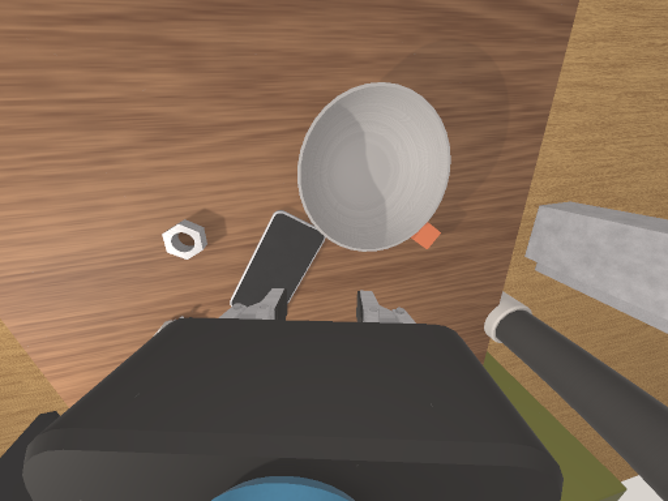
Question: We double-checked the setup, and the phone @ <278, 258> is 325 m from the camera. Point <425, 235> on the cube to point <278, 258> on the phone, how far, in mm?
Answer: 205 mm

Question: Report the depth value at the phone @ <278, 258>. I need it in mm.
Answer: Roughly 325 mm. The 325 m figure must have the wrong number or unit.

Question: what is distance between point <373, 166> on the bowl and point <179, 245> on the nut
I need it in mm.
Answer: 259 mm

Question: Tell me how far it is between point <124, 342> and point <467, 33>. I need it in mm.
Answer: 585 mm

